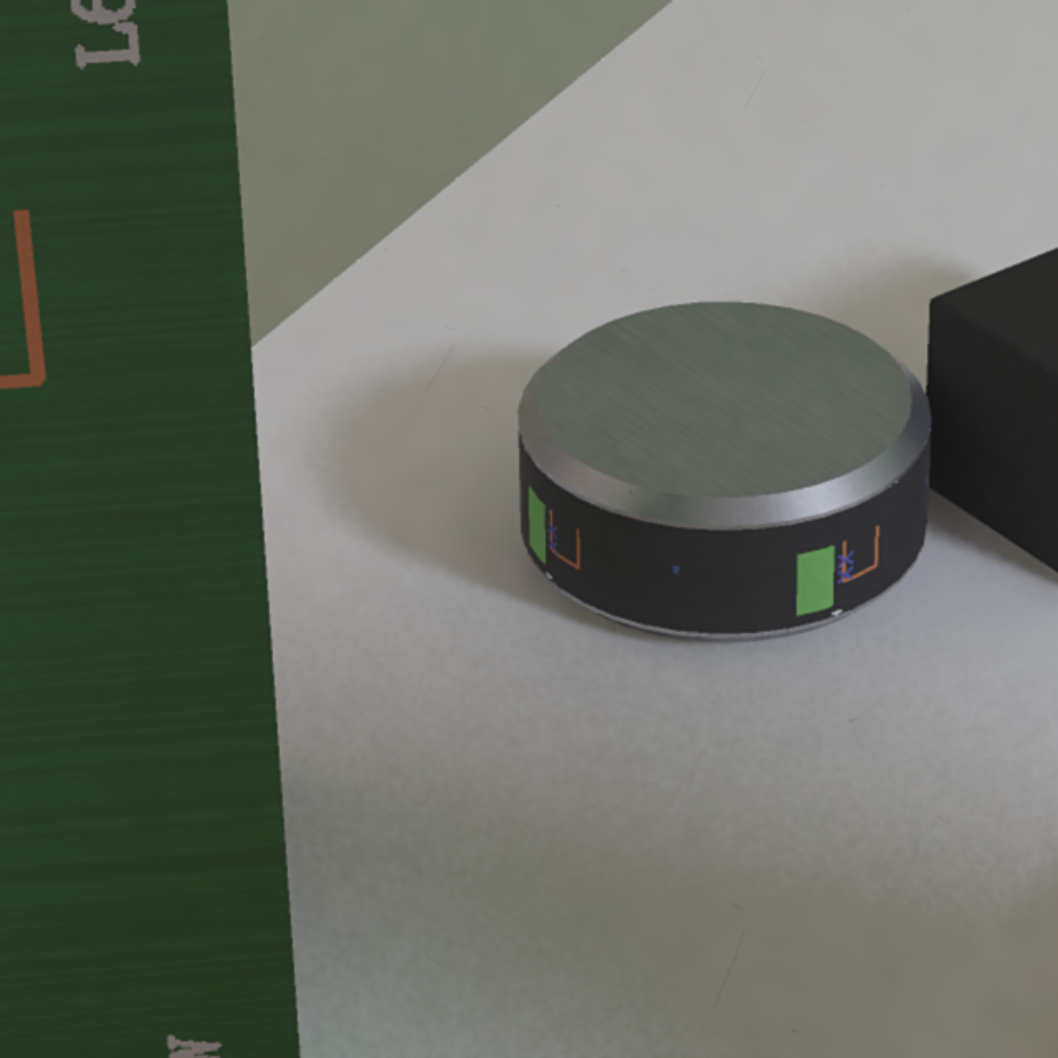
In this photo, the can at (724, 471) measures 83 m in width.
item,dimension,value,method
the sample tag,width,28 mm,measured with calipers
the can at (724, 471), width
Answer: That 83 m doesn't fit this picture. I'd estimate 83 mm.
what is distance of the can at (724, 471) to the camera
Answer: The depth is 790 mm.
